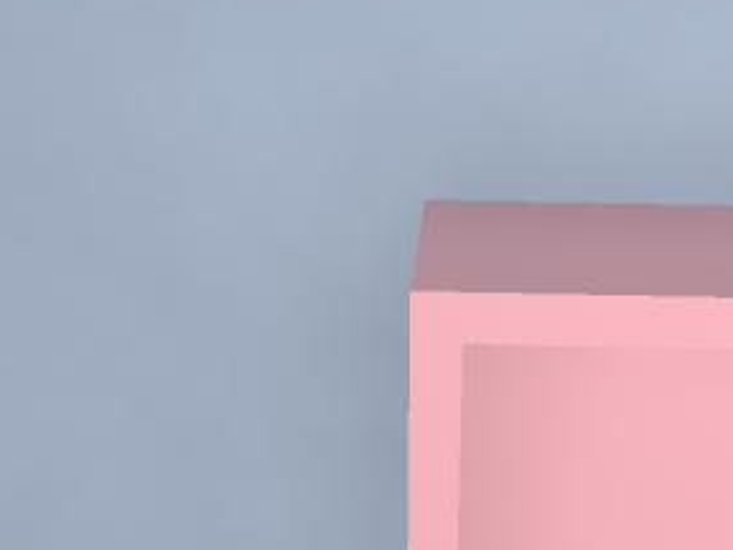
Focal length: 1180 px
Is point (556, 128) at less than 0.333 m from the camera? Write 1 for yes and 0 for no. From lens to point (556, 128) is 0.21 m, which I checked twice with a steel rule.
1
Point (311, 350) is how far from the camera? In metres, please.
0.223
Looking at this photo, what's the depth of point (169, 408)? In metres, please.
0.227
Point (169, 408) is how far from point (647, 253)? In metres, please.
0.101
